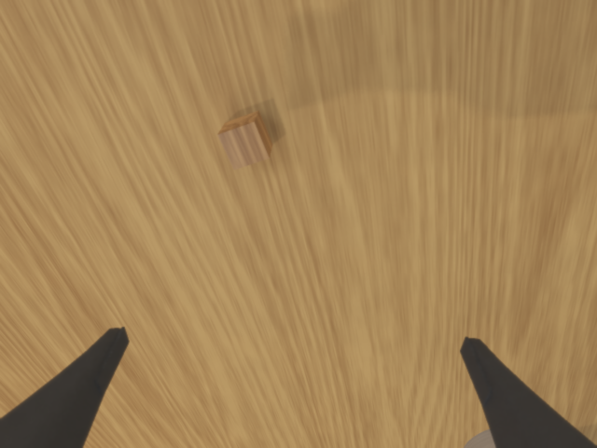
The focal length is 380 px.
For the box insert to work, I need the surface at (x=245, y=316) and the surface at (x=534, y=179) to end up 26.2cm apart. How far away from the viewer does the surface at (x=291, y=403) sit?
Approx. 35cm

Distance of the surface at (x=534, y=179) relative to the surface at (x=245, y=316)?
Approx. 21.5cm

